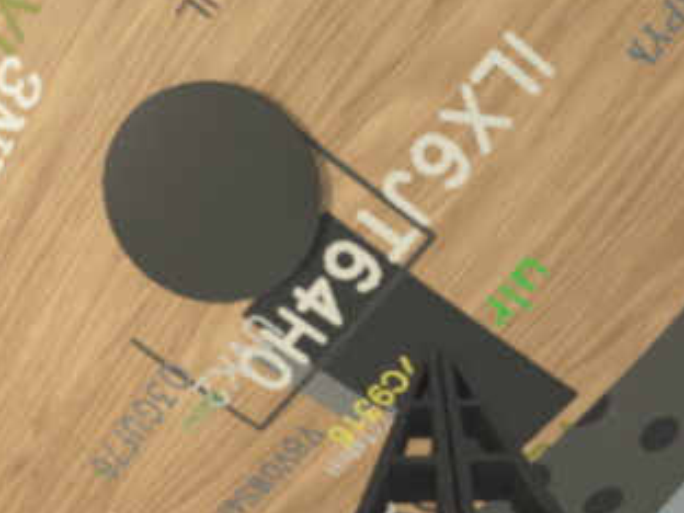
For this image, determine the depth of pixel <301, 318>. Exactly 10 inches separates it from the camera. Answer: Depth: 10 inches.
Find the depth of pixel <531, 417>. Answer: The depth is 10.5 inches.
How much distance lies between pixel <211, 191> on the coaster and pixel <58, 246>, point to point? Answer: I get 3.2 inches.
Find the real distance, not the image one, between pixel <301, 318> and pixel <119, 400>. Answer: It comes to 4.1 inches.
